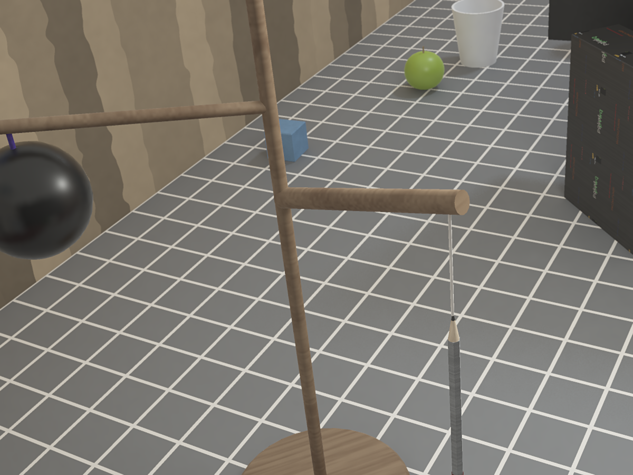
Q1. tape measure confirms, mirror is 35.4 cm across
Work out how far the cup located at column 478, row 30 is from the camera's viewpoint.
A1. Roughly 139.1 cm from the viewpoint.

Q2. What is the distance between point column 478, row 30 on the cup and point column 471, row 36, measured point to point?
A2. approx 1.3 cm

